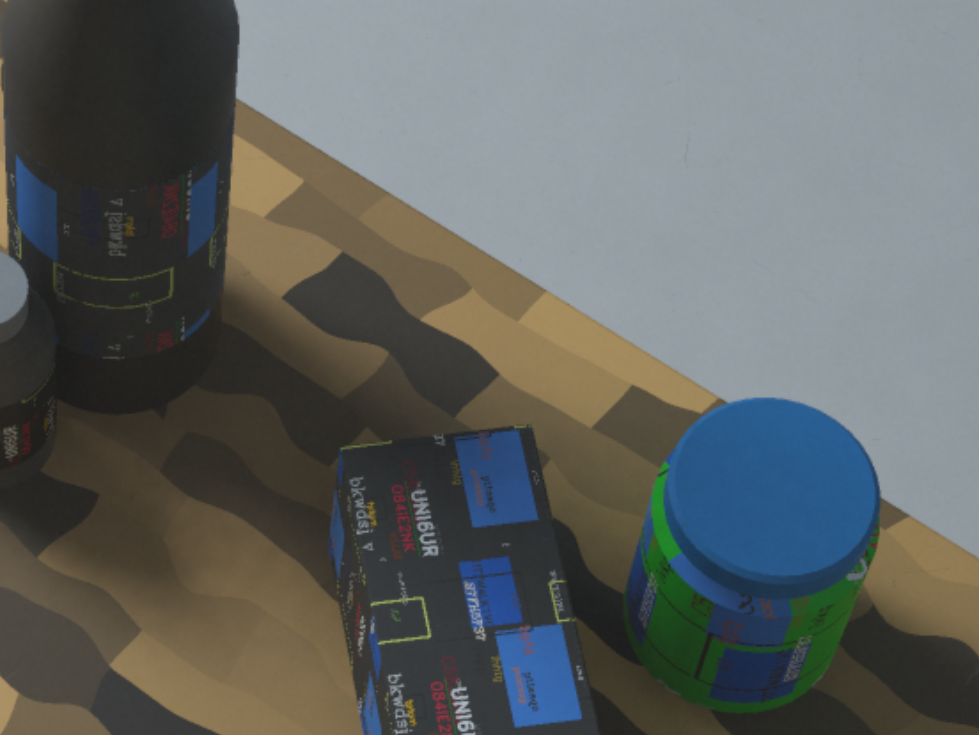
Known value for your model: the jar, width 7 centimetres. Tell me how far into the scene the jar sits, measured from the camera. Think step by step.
Physical size ≈ 7.0 cm, as given
Edge pixels: (648, 513), (855, 596)
Apparent size = √((855 − 648)² + (596 − 513)²) = 223 px
Focal length ≈ 3760 px
Distance = focal length × physical size ÷ apparent size = 3760 × 7.0 ÷ 223 = 118.0 cm
